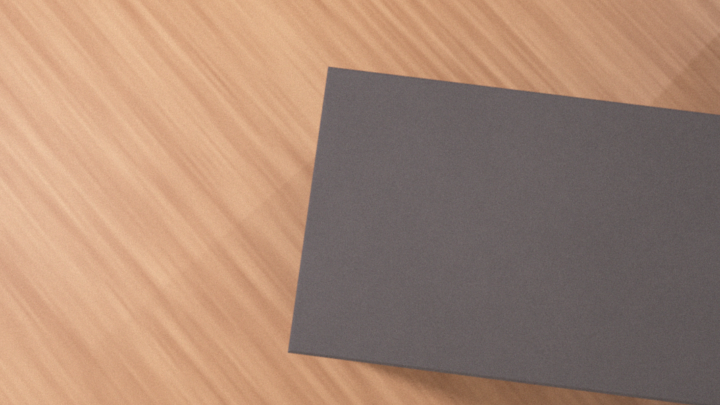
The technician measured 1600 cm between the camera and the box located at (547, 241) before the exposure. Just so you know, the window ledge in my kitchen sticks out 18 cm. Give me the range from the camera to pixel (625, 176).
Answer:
Around 19.4 cm
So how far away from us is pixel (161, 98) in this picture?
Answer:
Around 28.3 cm
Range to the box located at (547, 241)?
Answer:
I think there's been a mix-up: it looks like 19 cm, not 1600 cm.
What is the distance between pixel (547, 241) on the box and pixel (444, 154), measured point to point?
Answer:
Around 3.8 cm
